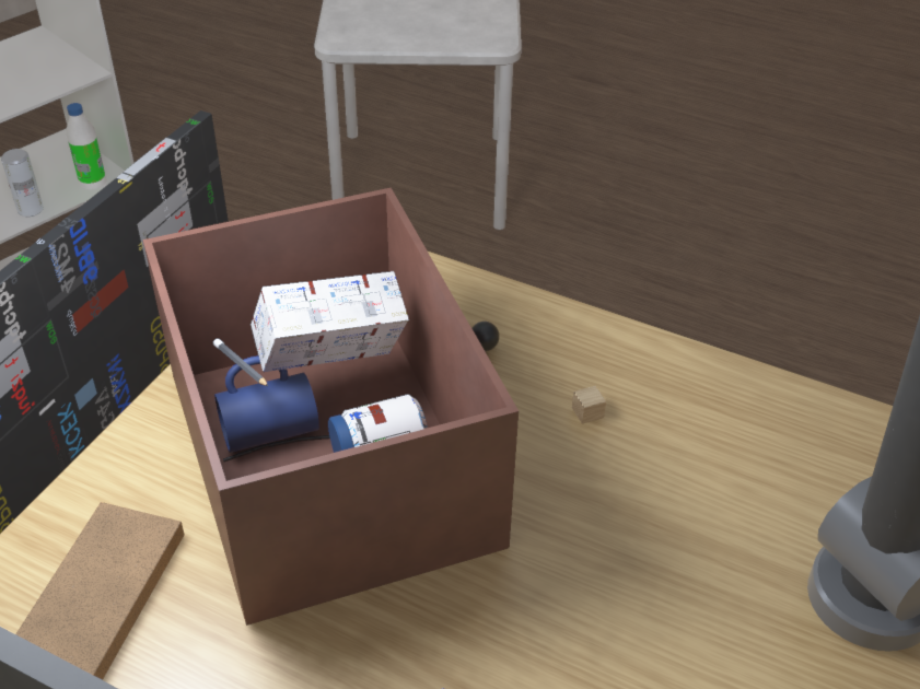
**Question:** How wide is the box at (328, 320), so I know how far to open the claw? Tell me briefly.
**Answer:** That'd be about 10 cm.

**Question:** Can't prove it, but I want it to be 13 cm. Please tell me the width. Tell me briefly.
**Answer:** 10 cm

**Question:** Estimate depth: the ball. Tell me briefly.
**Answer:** Estimated at 152 cm.

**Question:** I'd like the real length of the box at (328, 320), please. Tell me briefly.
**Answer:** I make the box at (328, 320) about 18 cm.

